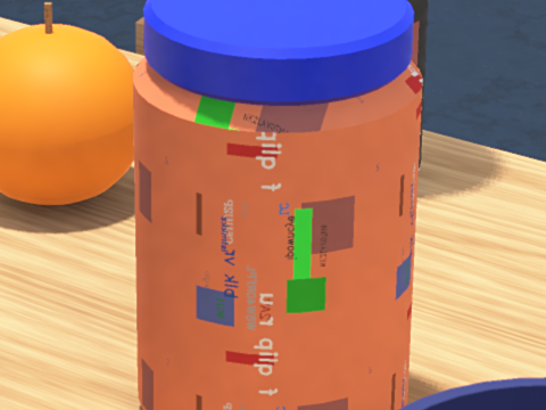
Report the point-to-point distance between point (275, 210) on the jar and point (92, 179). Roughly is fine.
That's roughly 0.17 m.

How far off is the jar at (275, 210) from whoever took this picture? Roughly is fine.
0.53 m from the camera.

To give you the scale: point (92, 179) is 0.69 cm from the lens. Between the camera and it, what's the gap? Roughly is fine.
It looks closer to 0.69 m, so I'd double-check that 0.69 cm.

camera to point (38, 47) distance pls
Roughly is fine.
The camera is 0.69 m from point (38, 47).

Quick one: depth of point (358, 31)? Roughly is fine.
I'd estimate 0.53 m.

